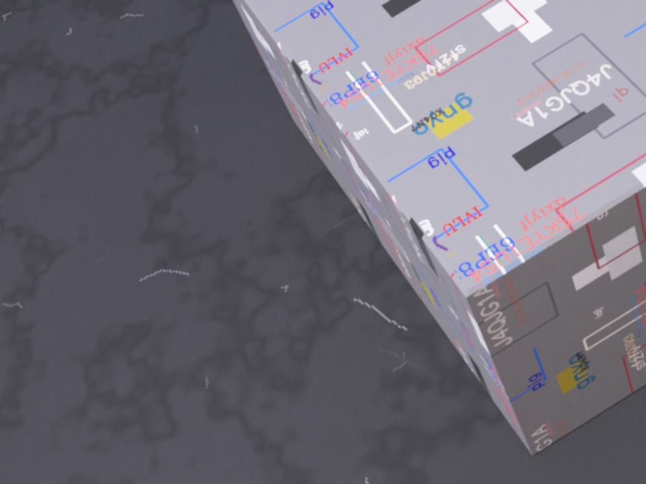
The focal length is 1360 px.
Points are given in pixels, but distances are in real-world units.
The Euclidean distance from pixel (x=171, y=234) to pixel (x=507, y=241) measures 14 centimetres.
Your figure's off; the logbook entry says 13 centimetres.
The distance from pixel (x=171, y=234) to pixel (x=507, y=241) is 13 centimetres.
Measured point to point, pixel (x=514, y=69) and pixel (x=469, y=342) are 5 centimetres apart.
